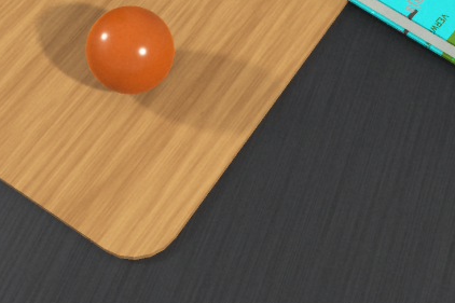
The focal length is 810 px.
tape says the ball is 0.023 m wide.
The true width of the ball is 0.023 m.
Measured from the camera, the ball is 0.206 m away.
